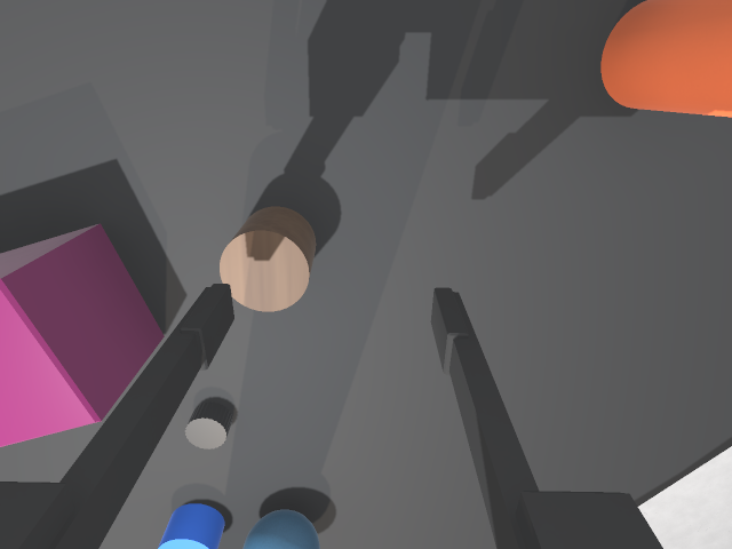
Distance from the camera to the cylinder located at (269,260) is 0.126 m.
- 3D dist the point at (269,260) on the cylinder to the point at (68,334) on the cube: 0.059 m
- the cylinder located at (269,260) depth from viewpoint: 0.126 m
